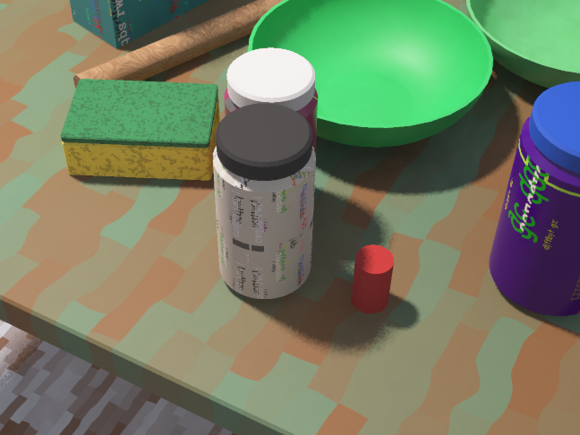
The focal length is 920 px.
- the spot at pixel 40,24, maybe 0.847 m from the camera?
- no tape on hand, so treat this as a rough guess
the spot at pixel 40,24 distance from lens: 0.832 m.
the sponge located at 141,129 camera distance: 0.673 m.
